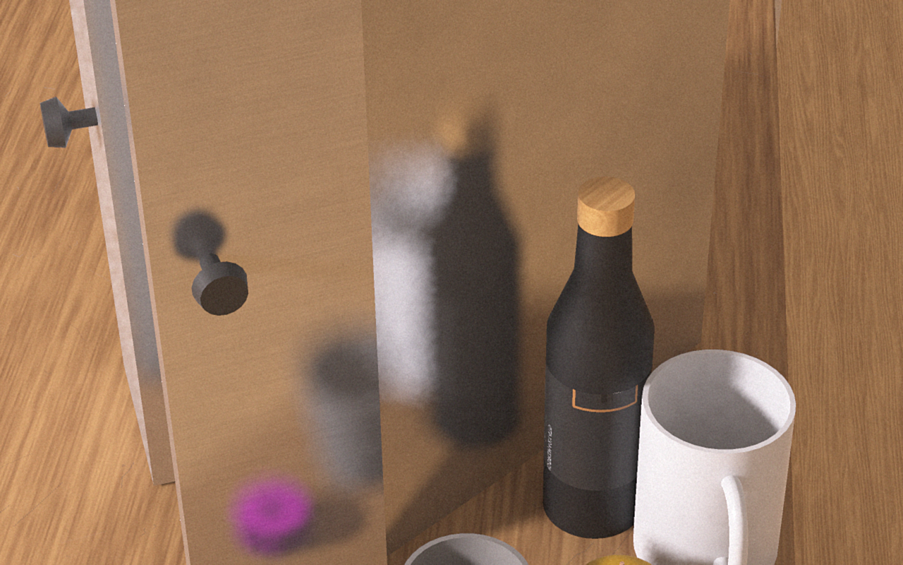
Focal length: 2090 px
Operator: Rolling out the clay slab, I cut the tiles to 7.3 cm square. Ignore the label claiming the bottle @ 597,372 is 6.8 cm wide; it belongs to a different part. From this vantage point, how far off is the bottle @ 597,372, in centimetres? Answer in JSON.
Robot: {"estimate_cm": 114.5}
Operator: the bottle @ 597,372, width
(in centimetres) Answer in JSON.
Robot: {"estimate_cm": 5.8}
